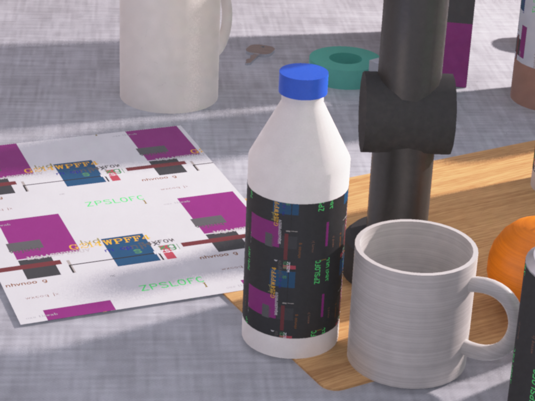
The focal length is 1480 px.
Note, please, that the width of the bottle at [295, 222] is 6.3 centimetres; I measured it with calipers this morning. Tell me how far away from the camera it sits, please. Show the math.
True span = 6.3 cm (given)
Opposite edges: (246, 208), (346, 213)
Apparent span = √((346 − 246)² + (213 − 208)²) = 100 px
Distance = focal length × true span ÷ apparent span = 1480 × 6.3 ÷ 100 = 93.2 cm
